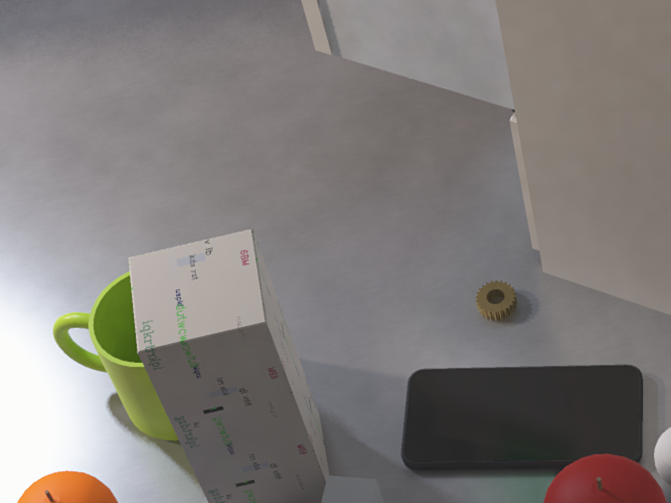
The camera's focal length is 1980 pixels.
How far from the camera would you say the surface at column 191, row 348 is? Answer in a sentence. The surface at column 191, row 348 sits about 106.7 centimetres away.
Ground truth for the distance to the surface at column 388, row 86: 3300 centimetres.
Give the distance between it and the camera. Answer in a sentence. I think there's been a mix-up: it looks like 141 centimetres, not 3300 centimetres.
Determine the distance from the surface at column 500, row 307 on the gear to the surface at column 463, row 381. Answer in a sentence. They're about 5.9 centimetres apart.
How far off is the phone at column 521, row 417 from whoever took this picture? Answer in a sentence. Its depth is about 121.4 centimetres.
